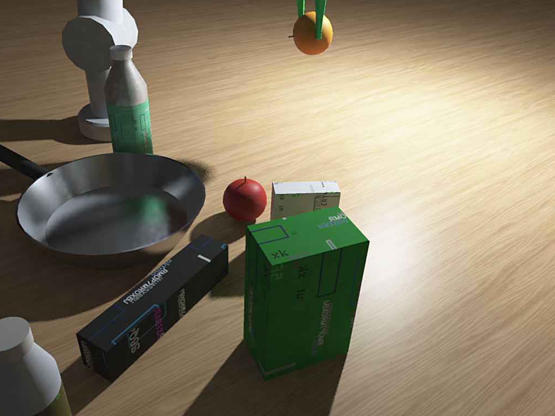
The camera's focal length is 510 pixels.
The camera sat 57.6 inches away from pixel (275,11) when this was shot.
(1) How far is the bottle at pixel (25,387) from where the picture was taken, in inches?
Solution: About 12.1 inches.
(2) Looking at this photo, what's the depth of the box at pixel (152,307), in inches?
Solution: About 17.6 inches.
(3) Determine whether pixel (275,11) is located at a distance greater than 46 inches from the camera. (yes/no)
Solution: Yes.
